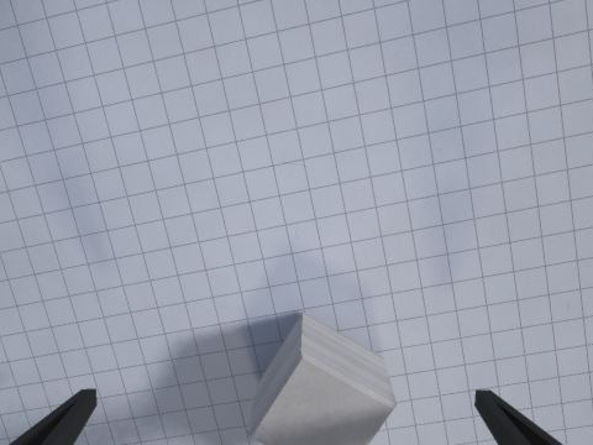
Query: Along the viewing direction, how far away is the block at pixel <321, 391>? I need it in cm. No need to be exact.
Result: 14
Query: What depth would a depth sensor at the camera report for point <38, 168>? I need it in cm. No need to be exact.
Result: 16
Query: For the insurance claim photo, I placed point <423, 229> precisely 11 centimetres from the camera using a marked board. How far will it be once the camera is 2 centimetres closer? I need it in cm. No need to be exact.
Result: 9
